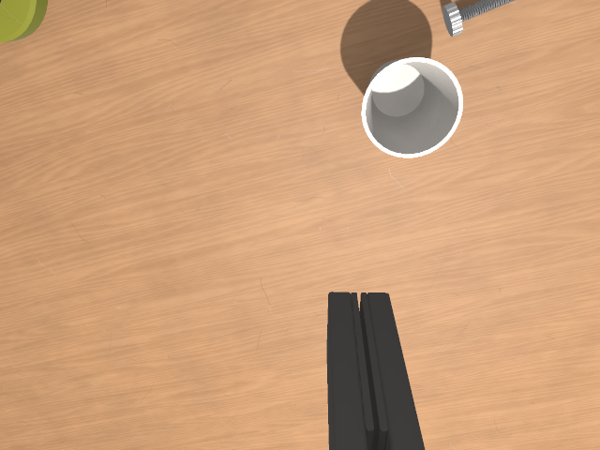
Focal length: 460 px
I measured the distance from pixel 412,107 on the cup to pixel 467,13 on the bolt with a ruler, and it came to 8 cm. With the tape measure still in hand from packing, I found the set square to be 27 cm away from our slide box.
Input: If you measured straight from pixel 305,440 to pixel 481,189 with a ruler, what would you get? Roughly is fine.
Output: ~38 cm
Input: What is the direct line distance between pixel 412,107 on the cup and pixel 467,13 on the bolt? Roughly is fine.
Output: 8 cm
